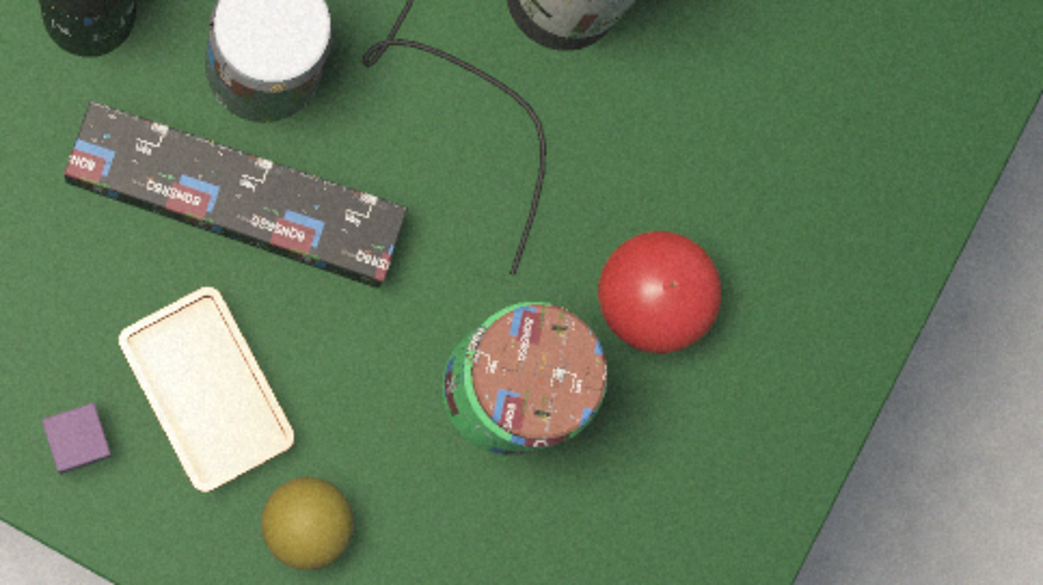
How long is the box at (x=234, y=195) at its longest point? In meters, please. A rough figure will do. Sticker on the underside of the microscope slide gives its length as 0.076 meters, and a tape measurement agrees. Around 0.2 meters
